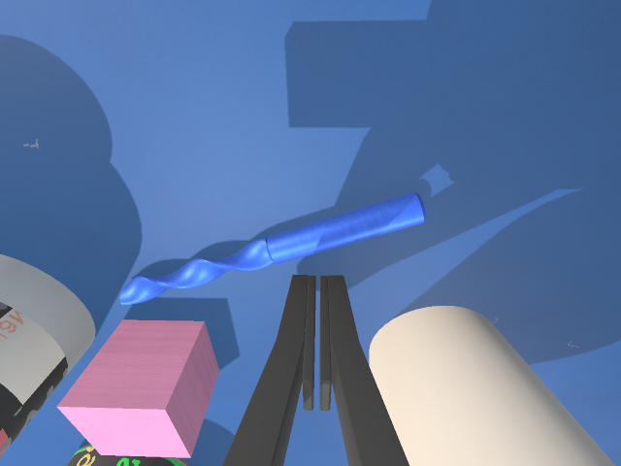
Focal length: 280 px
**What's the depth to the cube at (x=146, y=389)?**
Roughly 8.7 cm.

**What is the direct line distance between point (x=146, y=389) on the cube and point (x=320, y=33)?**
Roughly 11 cm.

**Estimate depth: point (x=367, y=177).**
Roughly 7.7 cm.

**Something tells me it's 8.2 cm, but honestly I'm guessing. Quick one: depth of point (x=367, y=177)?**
Roughly 7.7 cm.

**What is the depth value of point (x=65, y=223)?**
Roughly 8.8 cm.

